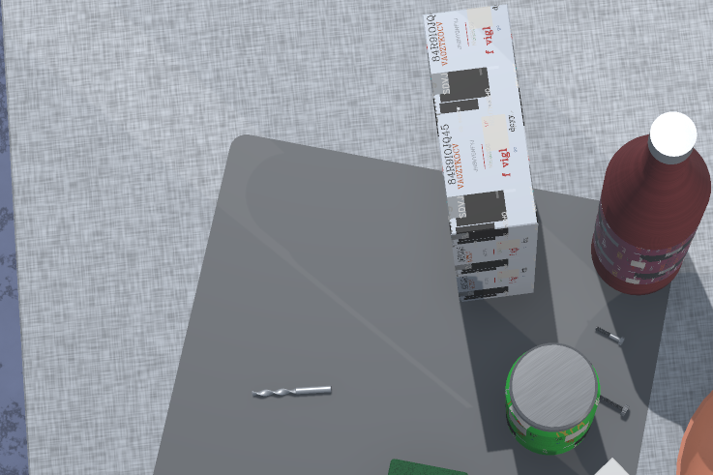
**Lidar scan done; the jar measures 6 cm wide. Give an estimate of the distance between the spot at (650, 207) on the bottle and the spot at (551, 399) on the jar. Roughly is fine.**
14 cm.

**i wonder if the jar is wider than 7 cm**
Nope.

